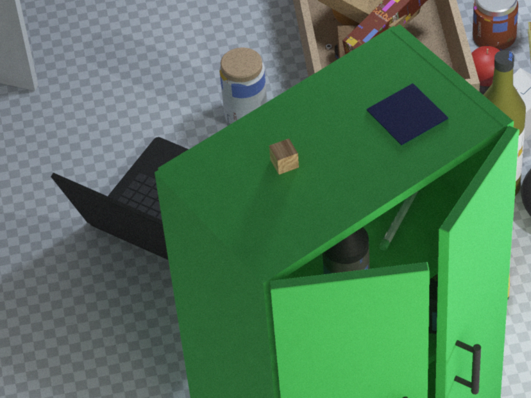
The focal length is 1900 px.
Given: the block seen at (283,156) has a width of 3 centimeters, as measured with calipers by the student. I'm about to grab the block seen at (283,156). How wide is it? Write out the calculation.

Physical span ≈ 3.0 cm (your figure)
No estimate is needed, so the answer is 3.0 cm.
